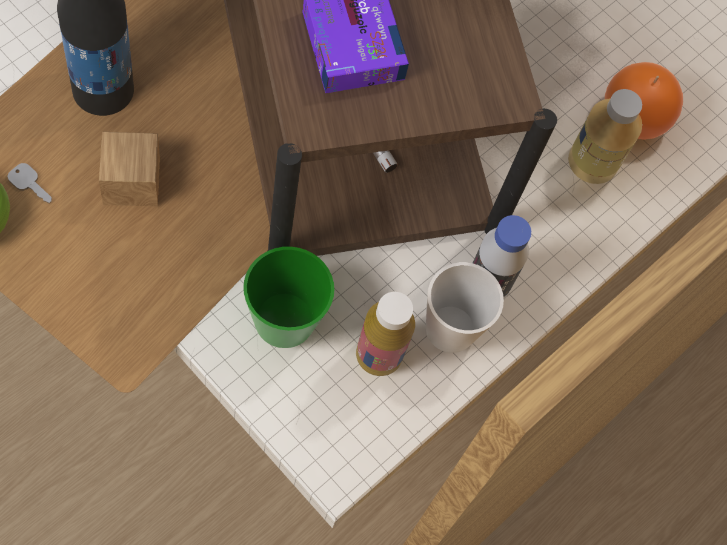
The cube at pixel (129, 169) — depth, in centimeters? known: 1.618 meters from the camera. Depth: 161.8 cm.
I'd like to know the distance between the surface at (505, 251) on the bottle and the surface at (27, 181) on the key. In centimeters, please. 62 cm
